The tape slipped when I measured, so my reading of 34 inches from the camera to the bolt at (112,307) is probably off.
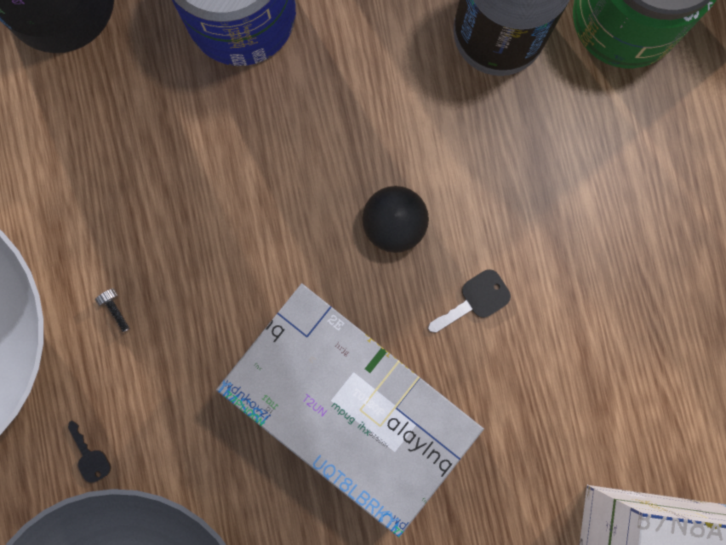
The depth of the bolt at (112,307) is 31 inches.
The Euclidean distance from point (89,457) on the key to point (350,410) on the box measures 7 inches.
